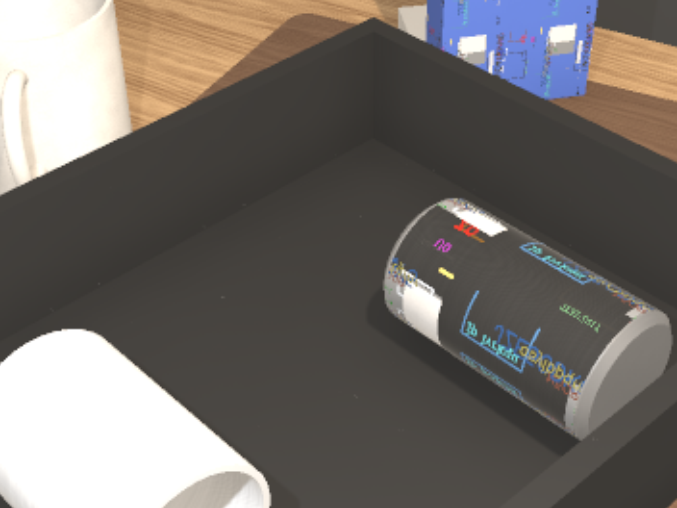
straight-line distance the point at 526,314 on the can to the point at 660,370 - 0.071 m
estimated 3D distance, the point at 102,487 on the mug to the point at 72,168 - 0.215 m
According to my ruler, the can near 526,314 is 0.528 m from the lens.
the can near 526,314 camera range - 0.528 m
